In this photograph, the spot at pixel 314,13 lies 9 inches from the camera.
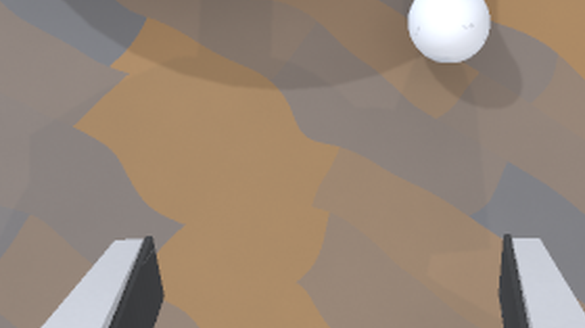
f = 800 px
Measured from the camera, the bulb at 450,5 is 8 inches away.
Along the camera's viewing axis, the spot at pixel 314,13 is 9 inches out.
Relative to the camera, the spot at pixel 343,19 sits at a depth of 9 inches.
